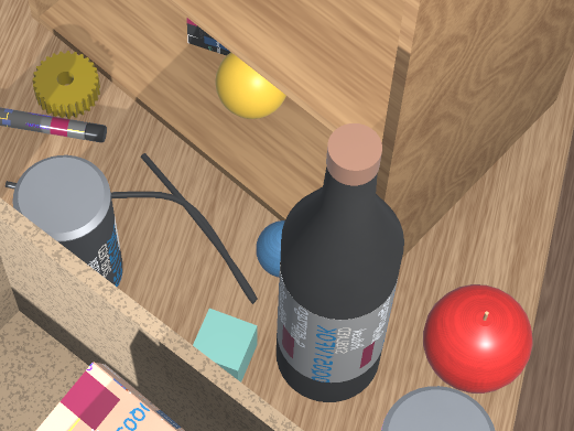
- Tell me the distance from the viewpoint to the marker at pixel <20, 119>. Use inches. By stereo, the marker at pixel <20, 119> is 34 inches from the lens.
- 34 inches
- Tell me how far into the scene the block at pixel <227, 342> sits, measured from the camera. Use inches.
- About 30.8 inches
